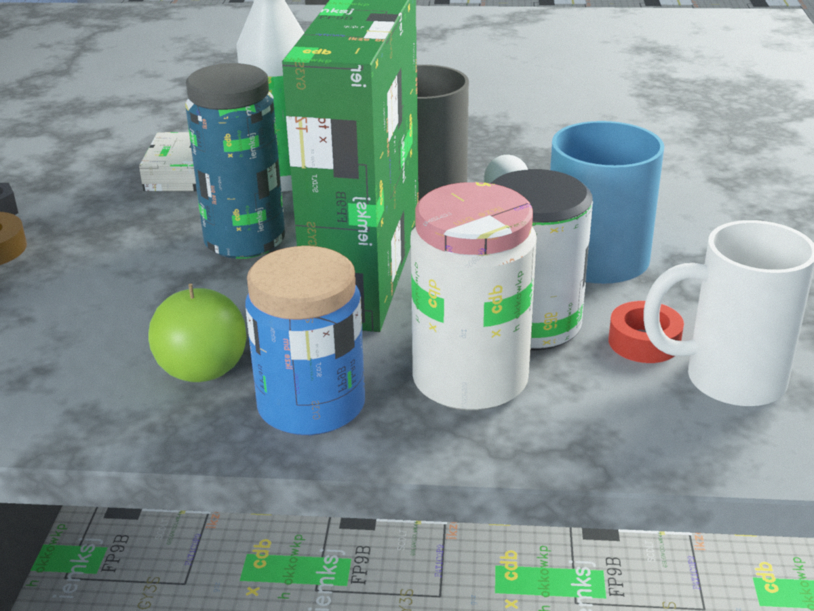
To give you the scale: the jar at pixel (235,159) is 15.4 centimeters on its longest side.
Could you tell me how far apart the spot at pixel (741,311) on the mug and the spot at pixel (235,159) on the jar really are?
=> 39 centimeters
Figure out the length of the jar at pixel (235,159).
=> 15.4 centimeters
